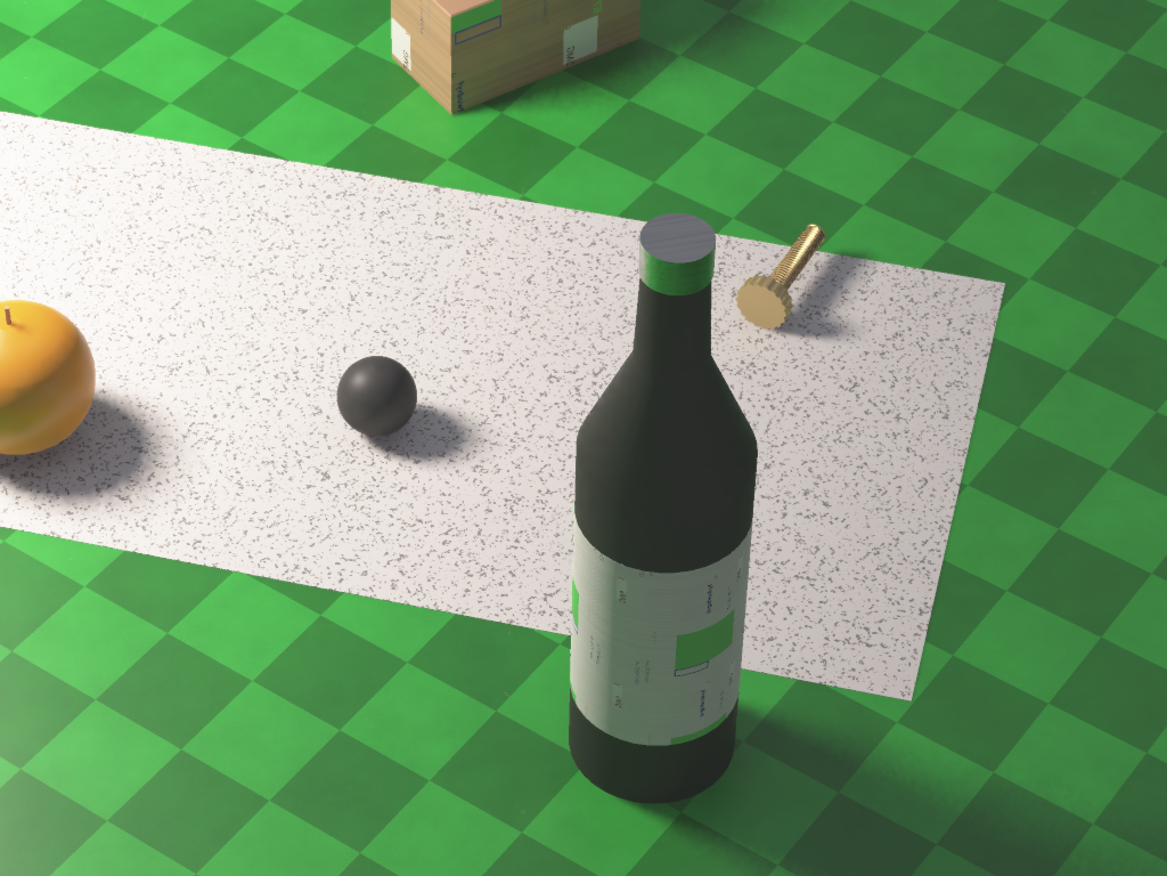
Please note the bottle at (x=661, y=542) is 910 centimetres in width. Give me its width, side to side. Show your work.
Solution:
910 centimetres can't be right, so I'll go by the picture.
Distance from the camera: about 137.4 cm
Endpoints: (575, 506), (753, 511)
Span in pixels = sqrt((753 - 575)^2 + (511 - 506)^2) = 178 px
Focal length: about 3280 px
Real span = distance from the camera * span in pixels / focal length = 137.4 * 178 / 3280 = 7.5 cm
